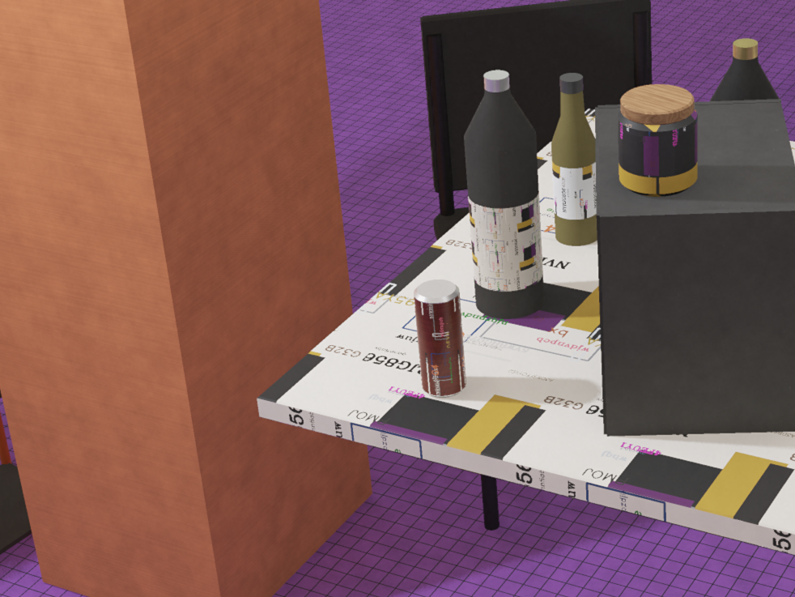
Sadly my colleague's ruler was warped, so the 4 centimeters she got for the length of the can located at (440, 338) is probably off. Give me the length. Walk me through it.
Distance from the camera: about 218.7 cm
Opposite edges: (435, 279), (445, 397)
Apparent size = sqrt((445 - 435)^2 + (397 - 279)^2) = 118 px
Focal length: about 1880 px
Real size = distance from the camera * apparent size / focal length = 218.7 * 118 / 1880 = 13.7 cm
